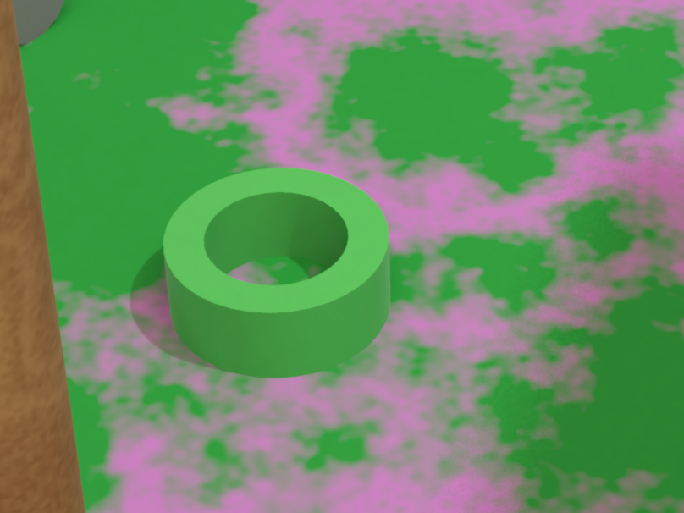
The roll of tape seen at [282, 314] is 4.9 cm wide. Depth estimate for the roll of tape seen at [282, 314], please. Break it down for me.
Actual span ~ 4.9 cm, as given
Edges: (167, 279), (389, 265)
Apparent span = sqrt((389 - 167)**2 + (279 - 265)**2) = 222 px
Focal length ~ 2340 px
Depth = focal length * actual span / apparent span = 2340 * 4.9 / 222 = 51.6 cm
